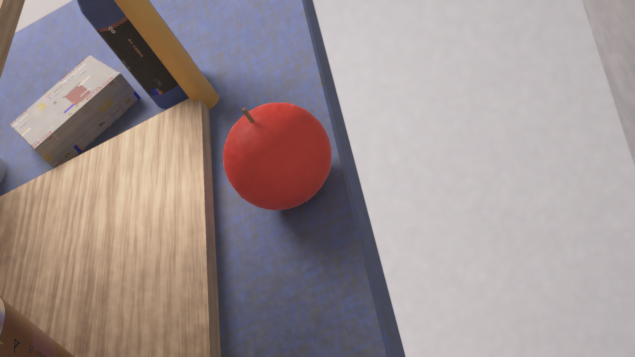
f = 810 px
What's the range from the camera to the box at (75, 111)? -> The depth is 645mm.
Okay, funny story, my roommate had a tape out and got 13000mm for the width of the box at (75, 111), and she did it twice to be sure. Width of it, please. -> It looks closer to 90mm, so I'd double-check that 13000mm.
